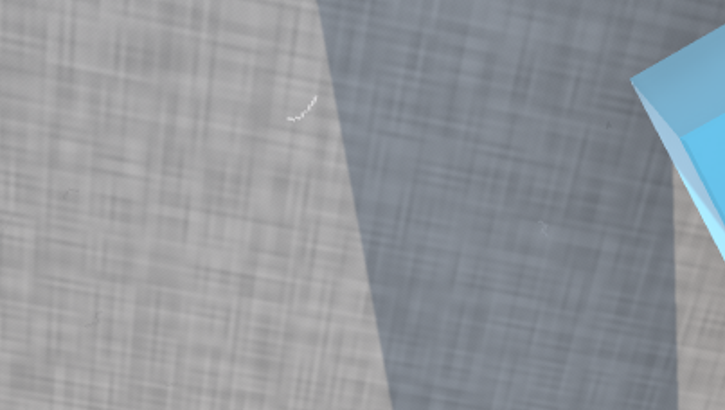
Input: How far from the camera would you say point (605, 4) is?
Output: 16.1 centimetres.
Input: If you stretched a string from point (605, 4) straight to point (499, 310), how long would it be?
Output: 5.8 centimetres.
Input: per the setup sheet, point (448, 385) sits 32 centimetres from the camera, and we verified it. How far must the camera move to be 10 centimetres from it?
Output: 22 centimetres.
